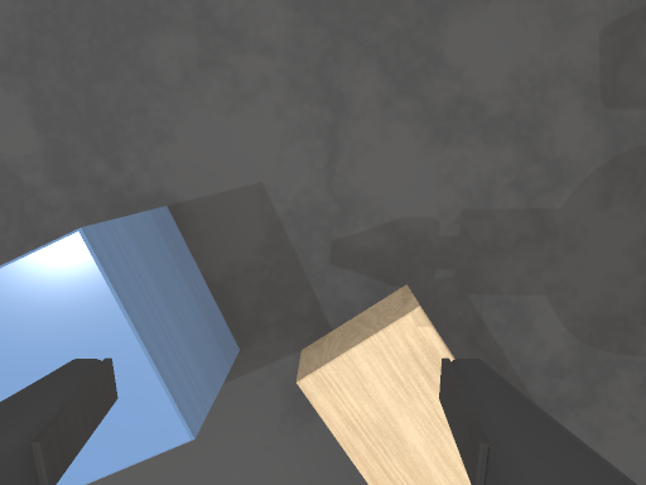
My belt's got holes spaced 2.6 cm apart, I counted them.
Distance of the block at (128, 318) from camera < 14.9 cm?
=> yep
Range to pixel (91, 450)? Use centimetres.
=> approximately 11.7 cm
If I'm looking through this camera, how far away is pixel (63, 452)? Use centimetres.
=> approximately 7.2 cm
